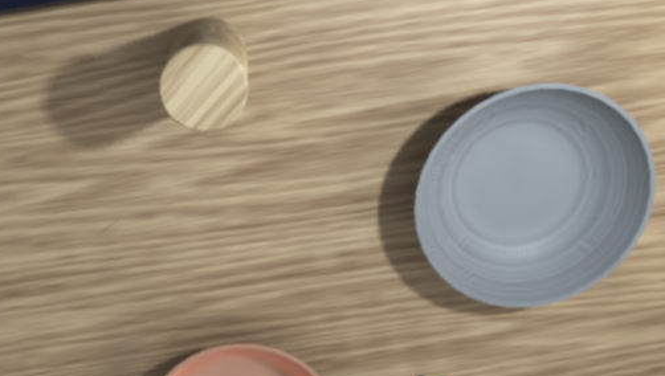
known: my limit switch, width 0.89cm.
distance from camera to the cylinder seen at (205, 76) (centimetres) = 38
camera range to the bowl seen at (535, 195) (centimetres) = 51
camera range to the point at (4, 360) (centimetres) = 52
